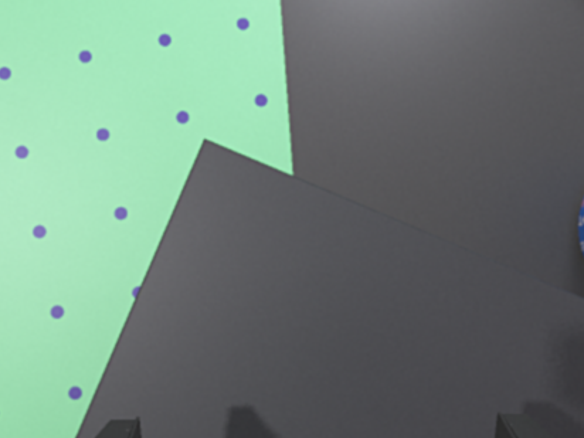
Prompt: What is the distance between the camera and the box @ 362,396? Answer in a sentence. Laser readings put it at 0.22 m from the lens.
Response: The camera is 0.22 m from the box @ 362,396.

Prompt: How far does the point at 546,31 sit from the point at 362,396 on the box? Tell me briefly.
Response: Straight line: 0.202 m.

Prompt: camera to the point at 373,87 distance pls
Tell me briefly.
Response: 0.3 m.

